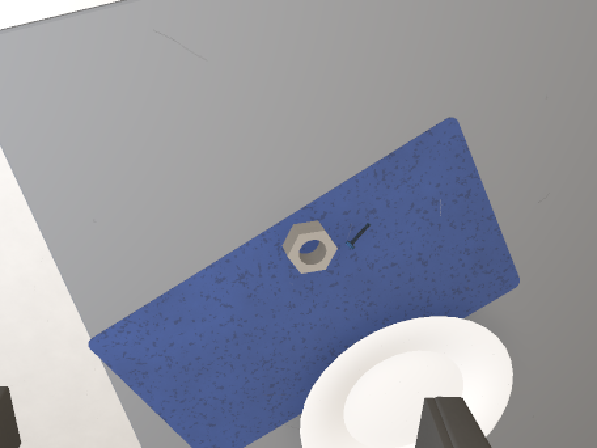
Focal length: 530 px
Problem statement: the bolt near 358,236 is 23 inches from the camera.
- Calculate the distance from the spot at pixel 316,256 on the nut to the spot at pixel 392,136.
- Roughly 5.8 inches
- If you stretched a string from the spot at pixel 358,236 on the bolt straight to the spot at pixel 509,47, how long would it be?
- Roughly 9.5 inches
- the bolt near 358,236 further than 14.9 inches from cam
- Yep
